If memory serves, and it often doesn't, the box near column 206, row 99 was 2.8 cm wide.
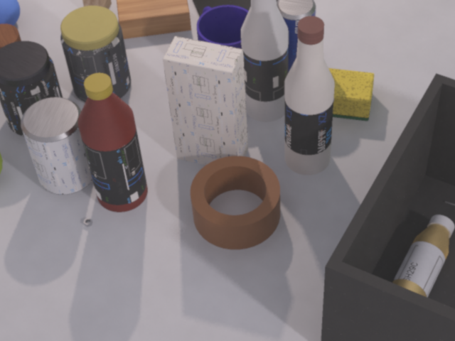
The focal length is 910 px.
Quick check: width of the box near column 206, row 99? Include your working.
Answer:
Depth ≈ 111.4 cm
Opposite edges: (168, 101), (244, 97)
Apparent span = √((244 - 168)² + (101 - 97)²) = 76 px
True span = depth × apparent span / focal length = 111.4 × 76 / 910 = 9.3 cm
